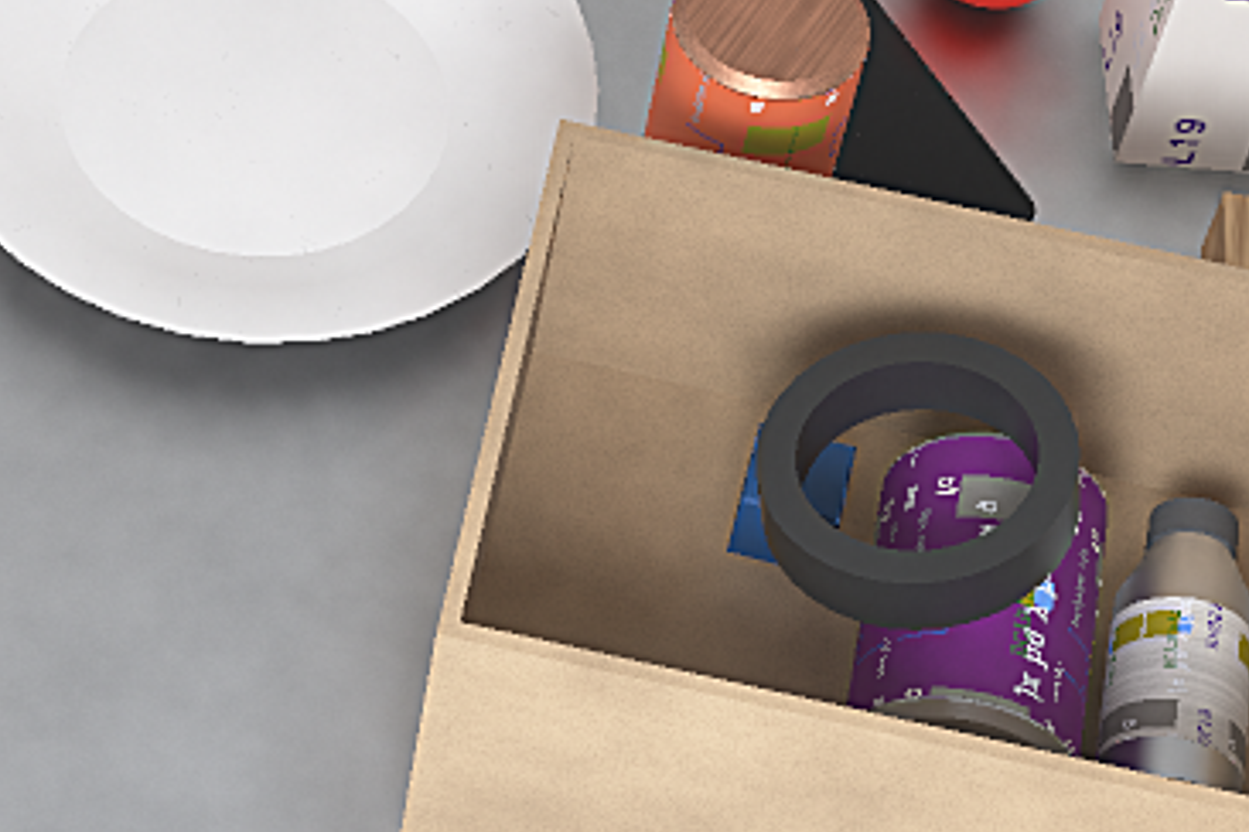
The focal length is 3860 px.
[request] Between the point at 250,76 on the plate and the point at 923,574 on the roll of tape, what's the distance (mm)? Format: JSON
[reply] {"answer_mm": 345}
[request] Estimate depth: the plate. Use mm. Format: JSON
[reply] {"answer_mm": 1381}
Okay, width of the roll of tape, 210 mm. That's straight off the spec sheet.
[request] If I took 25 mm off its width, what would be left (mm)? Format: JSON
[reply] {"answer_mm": 185}
